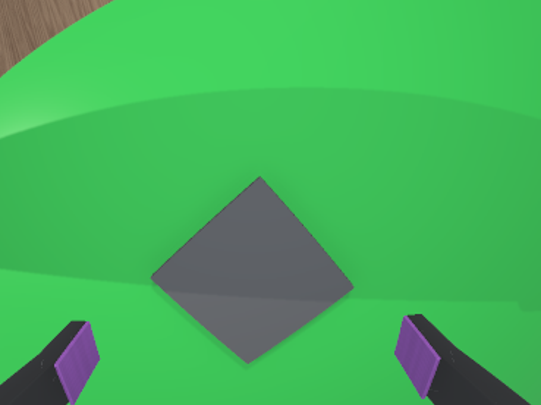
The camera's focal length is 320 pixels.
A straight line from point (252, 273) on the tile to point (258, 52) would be 116 mm long.
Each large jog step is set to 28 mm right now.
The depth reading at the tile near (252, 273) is 170 mm.
